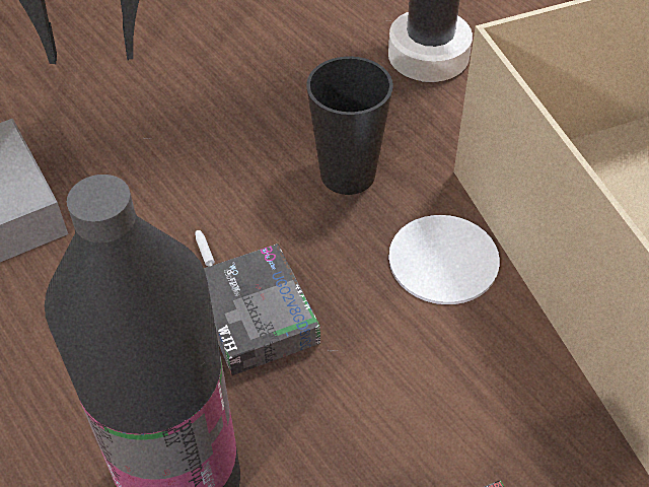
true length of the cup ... 124 millimetres
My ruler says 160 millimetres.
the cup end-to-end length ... 160 millimetres
